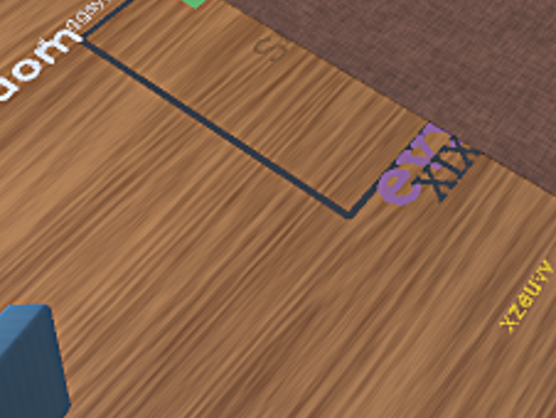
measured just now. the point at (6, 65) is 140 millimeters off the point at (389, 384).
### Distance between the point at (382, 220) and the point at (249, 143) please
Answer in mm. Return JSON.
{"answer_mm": 42}

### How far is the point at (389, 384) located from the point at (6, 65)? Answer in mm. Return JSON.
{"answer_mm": 140}

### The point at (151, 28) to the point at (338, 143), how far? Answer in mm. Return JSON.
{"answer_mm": 68}

